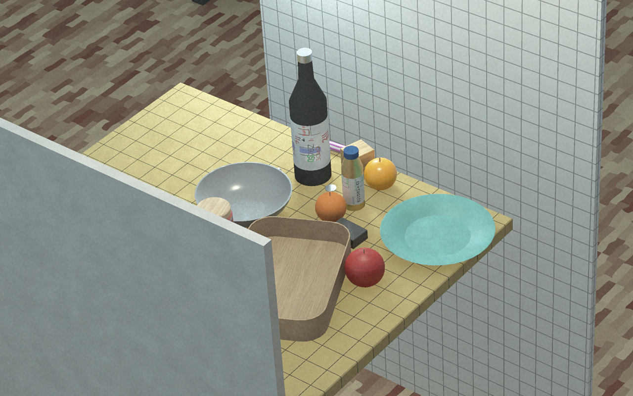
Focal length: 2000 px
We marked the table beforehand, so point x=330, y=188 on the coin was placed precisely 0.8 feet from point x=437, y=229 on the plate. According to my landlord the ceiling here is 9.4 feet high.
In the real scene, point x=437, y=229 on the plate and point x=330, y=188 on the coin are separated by 0.8 feet, point to point.
